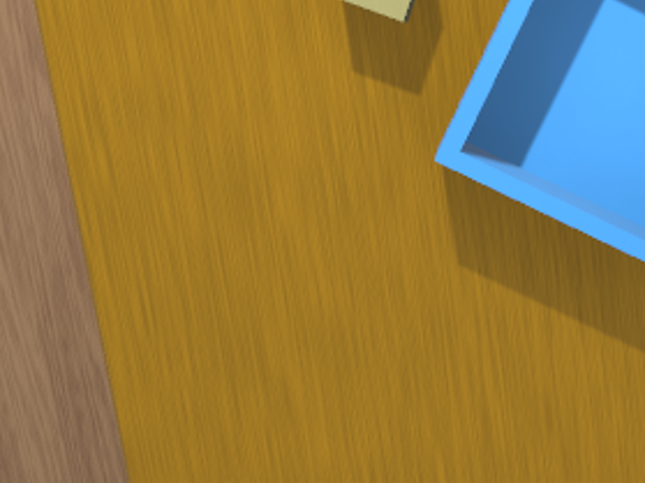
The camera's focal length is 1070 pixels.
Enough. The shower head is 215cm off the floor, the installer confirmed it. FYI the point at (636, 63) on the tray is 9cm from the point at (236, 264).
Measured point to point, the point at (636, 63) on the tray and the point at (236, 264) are 9cm apart.
